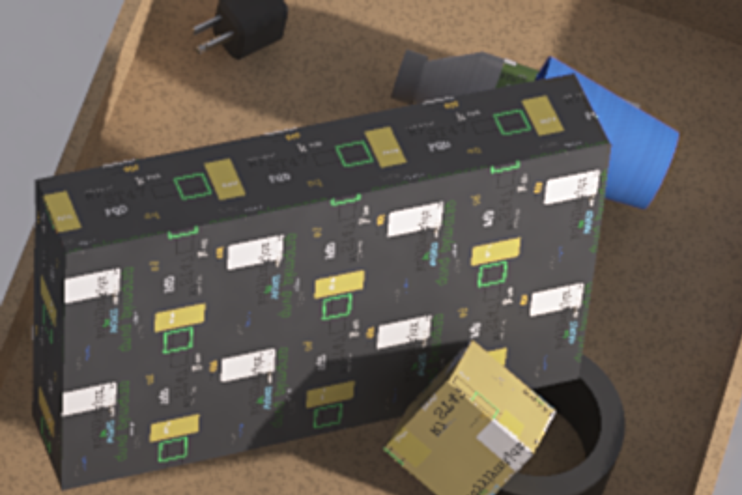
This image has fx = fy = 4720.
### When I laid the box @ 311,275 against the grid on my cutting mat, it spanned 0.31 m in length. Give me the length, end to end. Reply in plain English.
The stated value is 0.31 m.

